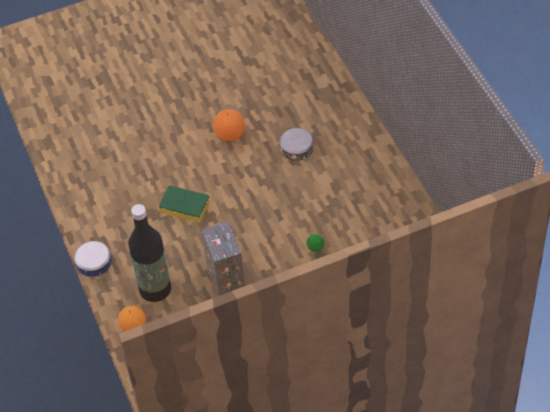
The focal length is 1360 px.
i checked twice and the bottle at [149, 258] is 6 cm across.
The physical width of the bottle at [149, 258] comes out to 6 cm.
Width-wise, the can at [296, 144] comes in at 7 cm.
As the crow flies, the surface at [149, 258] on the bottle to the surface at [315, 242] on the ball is 34 cm.
